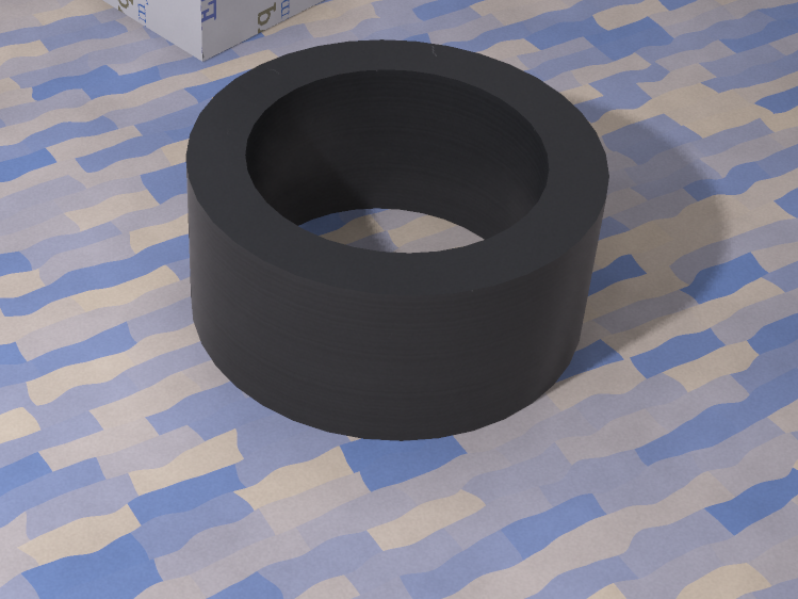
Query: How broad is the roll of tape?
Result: 100mm or so.
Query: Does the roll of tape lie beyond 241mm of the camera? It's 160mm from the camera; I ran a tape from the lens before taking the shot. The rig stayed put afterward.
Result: No
